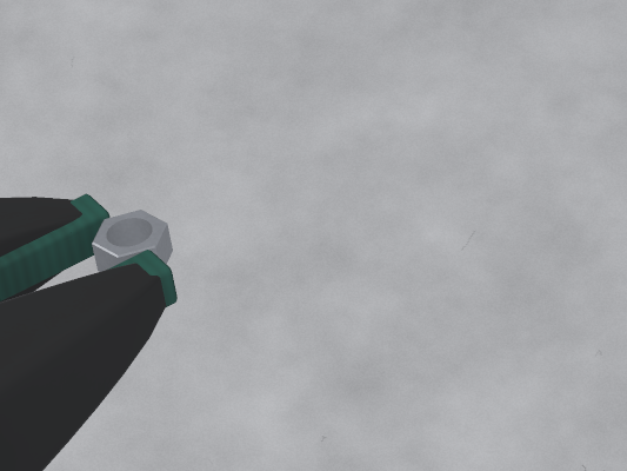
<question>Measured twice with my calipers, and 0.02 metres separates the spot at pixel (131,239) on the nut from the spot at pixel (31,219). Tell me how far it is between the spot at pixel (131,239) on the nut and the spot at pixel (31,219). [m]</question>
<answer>0.02 metres</answer>
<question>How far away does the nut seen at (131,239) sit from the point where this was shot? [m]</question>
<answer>about 0.94 metres</answer>
